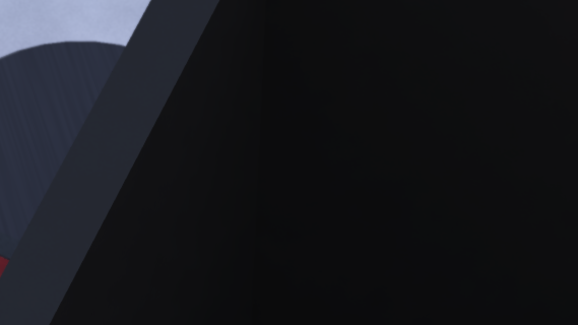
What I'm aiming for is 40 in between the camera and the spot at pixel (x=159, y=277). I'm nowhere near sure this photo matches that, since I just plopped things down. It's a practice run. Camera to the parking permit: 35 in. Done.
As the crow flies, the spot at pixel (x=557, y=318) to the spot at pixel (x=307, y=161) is 3 in.
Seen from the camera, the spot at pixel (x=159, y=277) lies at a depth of 30 in.
